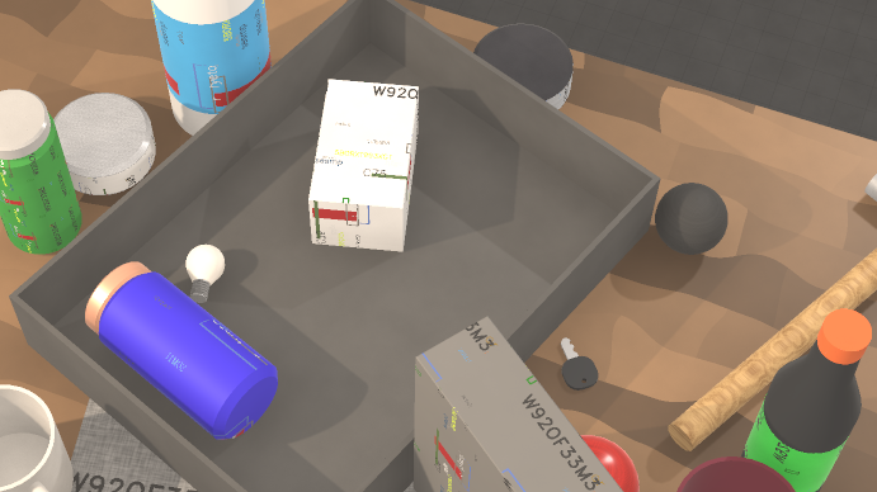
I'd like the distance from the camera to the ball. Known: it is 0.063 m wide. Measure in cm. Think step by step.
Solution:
Physical size ≈ 6.3 cm (given)
Edge pixels: (655, 218), (727, 218)
Size in pixels = 727 - 655 = 72 px
Focal length ≈ 1650 px
Depth = focal length × physical size / size in pixels = 1650 × 6.3 / 72 = 144.4 cm
